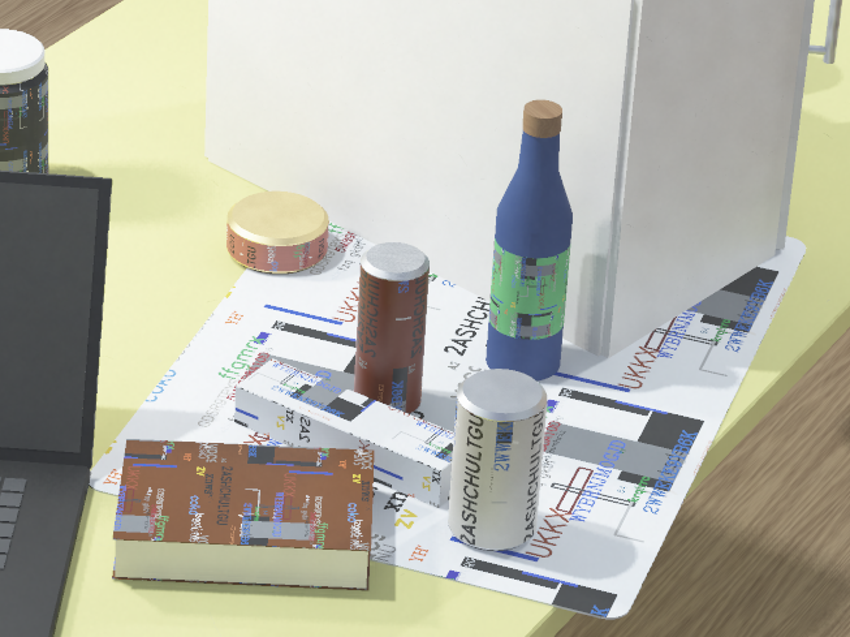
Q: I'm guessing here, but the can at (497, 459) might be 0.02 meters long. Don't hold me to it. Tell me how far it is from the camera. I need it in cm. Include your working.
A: Physical size ≈ 13.5 cm
Edge pixels: (489, 550), (504, 368)
Apparent size = √((504 - 489)² + (550 - 368)²) = 183 px
Focal length ≈ 3430 px
Distance from the camera = focal length × physical size / apparent size = 3430 × 13.5 / 183 = 253.0 cm
